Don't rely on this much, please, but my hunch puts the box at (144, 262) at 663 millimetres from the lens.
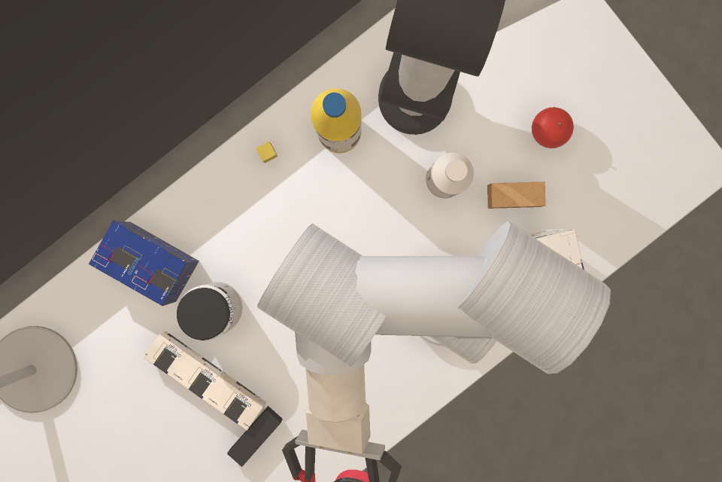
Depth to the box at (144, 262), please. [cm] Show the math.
True size: about 13.8 cm
Endpoints: (102, 239), (185, 285)
Size in pixels = sqrt((185 - 102)^2 + (285 - 239)^2) = 95 px
Focal length: about 680 px
Depth = focal length * true size / size in pixels = 680 * 13.8 / 95 = 98.8 cm
